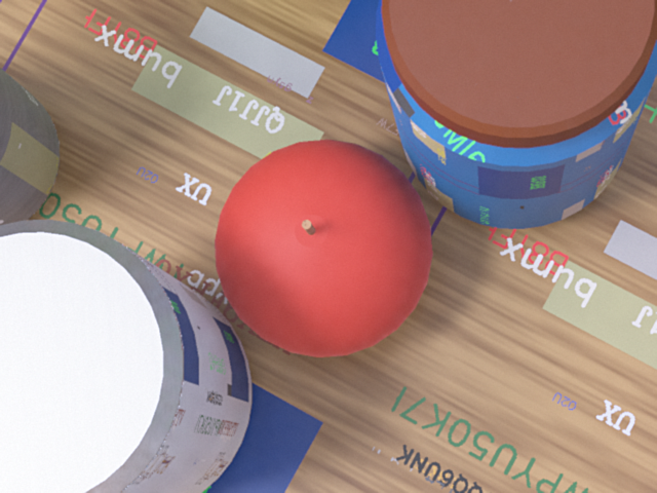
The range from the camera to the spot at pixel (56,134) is 47.3 centimetres.
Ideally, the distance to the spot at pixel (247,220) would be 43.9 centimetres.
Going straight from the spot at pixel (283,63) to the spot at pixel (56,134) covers 7.7 centimetres.
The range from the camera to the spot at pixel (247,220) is 41 centimetres.
